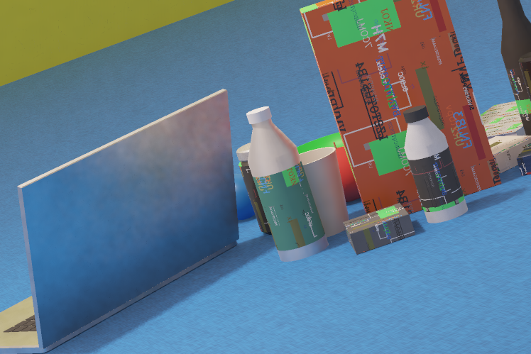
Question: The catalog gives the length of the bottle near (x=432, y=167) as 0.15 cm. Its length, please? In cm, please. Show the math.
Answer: 0.15 cm can't be right, so I'll go by the picture.
Distance from the camera: about 229.0 cm
Opposite edges: (413, 107), (449, 219)
Apparent size = sqrt((449 - 413)^2 + (219 - 107)^2) = 118 px
Focal length: about 1850 px
Real size = distance from the camera * apparent size / focal length = 229.0 * 118 / 1850 = 14.6 cm
